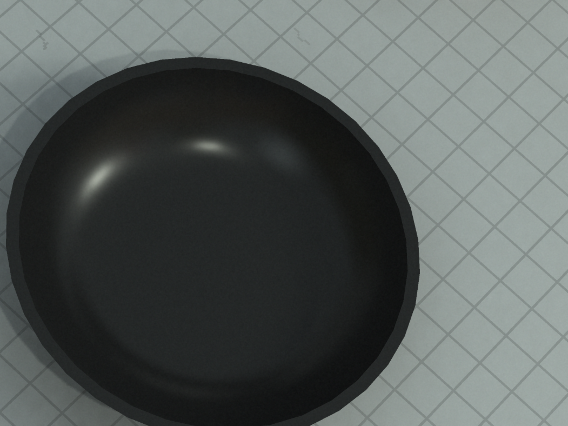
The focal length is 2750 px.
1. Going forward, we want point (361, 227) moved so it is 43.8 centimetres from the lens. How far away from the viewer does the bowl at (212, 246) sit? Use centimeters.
about 66.4 cm
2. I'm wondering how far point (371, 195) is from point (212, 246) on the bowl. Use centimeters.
about 4 cm
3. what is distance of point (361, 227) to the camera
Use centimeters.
about 66.6 cm
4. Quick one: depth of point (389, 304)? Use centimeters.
about 65.3 cm
